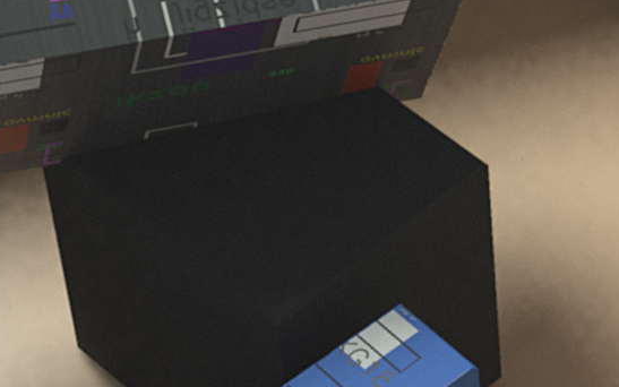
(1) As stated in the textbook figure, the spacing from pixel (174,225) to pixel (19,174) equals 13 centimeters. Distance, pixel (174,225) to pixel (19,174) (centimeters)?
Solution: 13
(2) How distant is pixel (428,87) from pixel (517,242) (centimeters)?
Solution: 5.9
